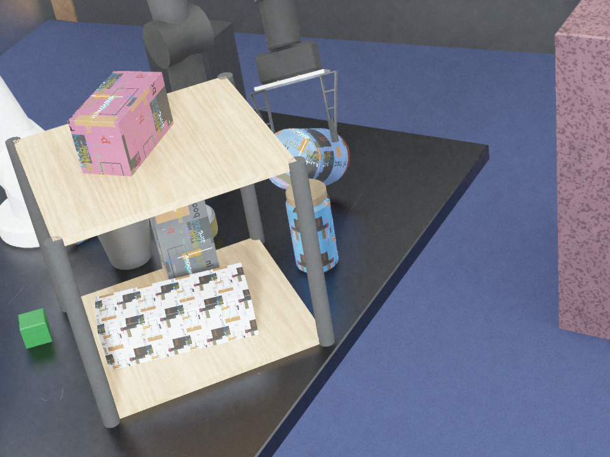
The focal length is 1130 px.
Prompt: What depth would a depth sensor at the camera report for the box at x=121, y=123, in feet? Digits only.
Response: 4.3

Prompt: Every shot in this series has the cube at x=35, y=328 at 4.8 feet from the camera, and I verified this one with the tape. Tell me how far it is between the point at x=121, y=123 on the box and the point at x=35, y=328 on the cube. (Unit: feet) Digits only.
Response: 1.2

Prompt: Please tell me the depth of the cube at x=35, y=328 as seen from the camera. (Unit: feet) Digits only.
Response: 4.8

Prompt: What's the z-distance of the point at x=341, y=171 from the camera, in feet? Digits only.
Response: 5.4

